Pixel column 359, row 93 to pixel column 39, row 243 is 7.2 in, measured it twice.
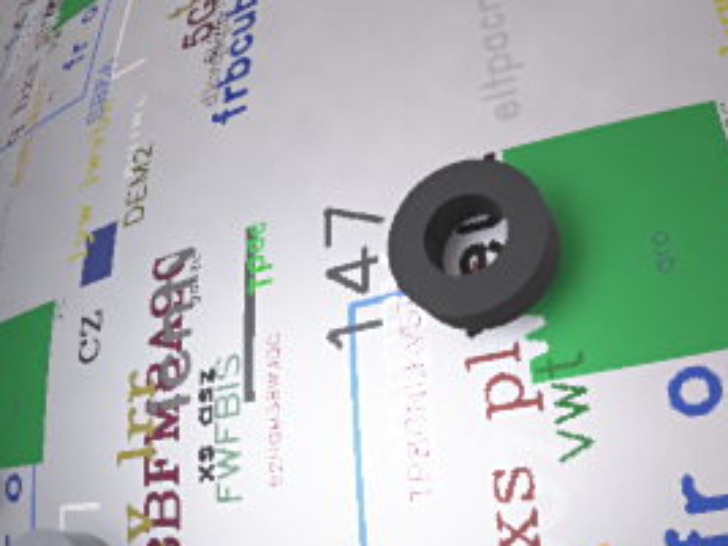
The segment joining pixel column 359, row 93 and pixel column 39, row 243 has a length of 7.2 in.
